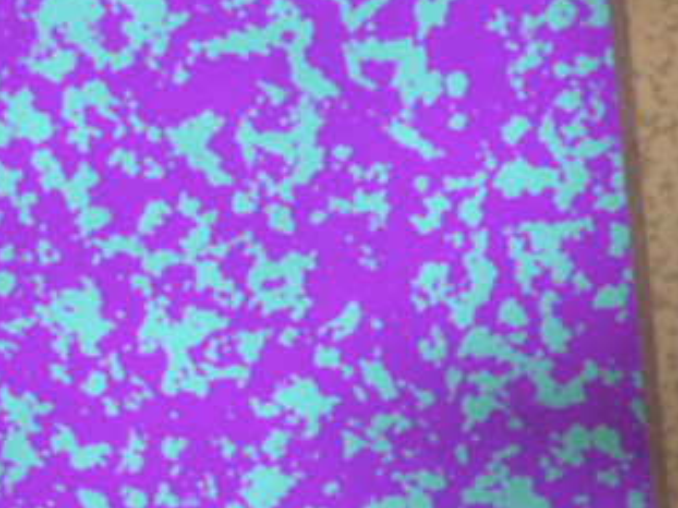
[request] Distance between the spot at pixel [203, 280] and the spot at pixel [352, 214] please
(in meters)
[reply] Approx. 0.038 m
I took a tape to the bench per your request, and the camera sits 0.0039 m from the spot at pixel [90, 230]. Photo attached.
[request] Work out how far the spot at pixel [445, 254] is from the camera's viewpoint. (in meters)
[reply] Approx. 0.231 m
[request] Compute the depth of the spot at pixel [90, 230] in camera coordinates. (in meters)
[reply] It looks closer to 0.239 m, so I'd double-check that 0.0039 m.
